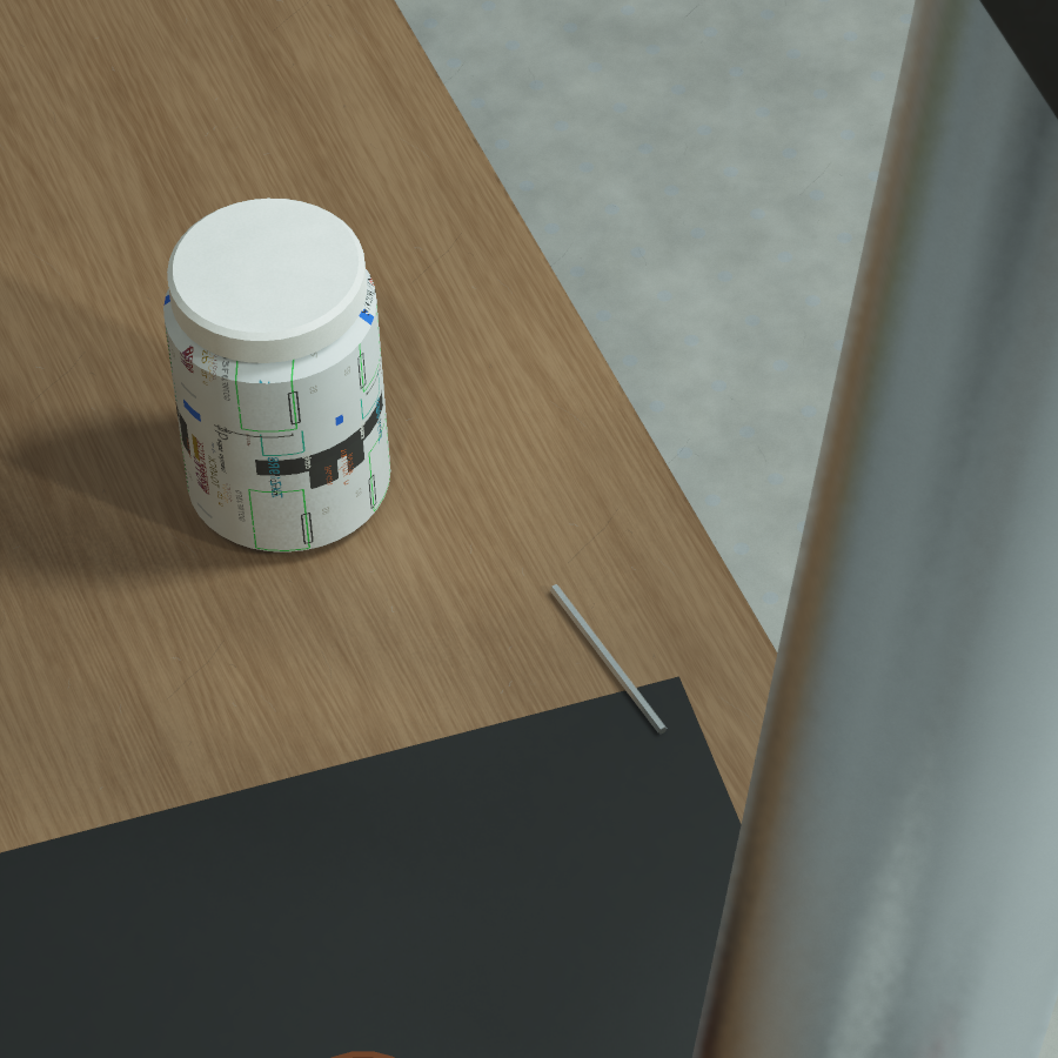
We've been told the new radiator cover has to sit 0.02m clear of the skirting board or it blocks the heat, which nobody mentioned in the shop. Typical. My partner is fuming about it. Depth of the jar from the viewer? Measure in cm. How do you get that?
True span ≈ 7.2 cm
Edges: (173, 385), (381, 364)
Apparent span = √((381 − 173)² + (385 − 364)²) = 209 px
Focal length ≈ 4270 px
Depth = focal length × true span ÷ apparent span = 4270 × 7.2 ÷ 209 = 147.1 cm
